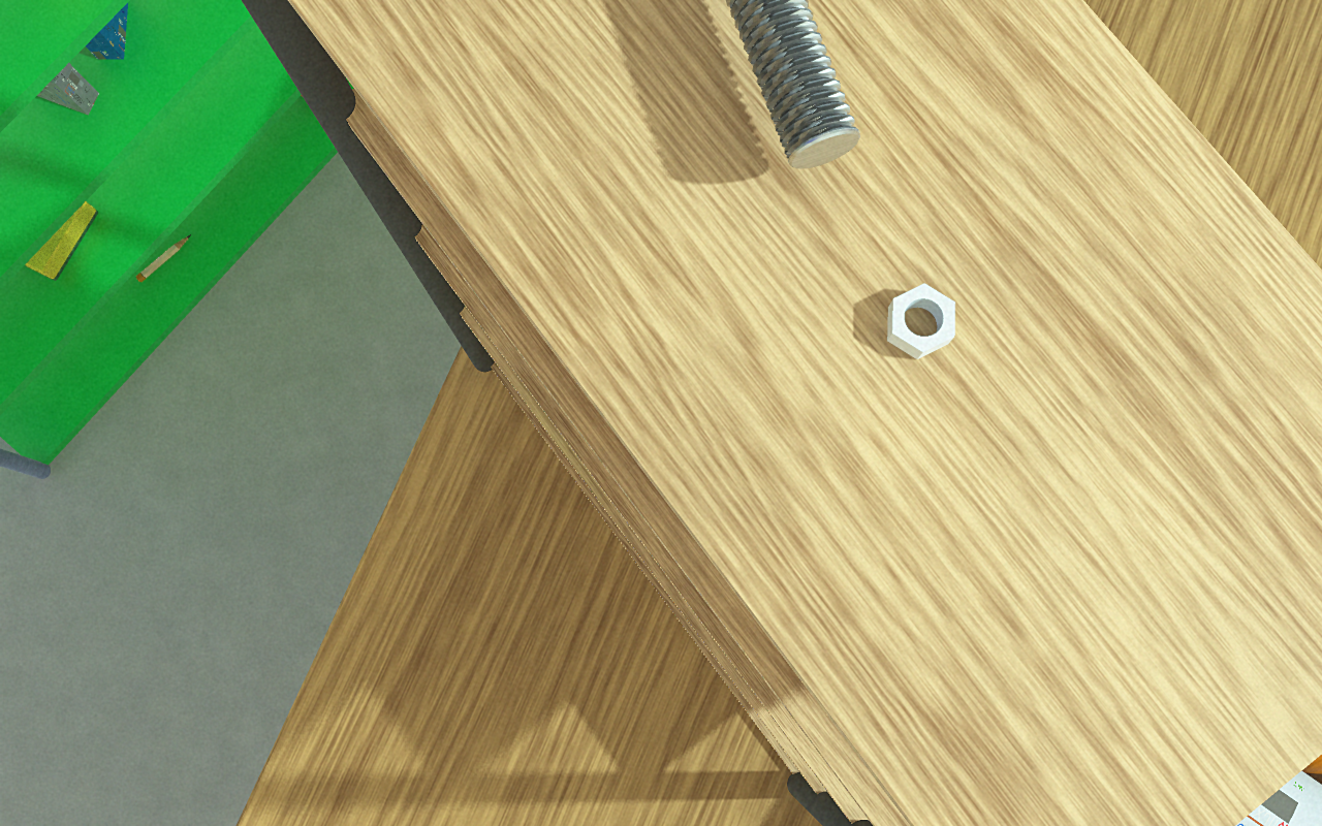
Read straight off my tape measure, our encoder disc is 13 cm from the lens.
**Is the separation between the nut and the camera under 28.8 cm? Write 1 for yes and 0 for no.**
0

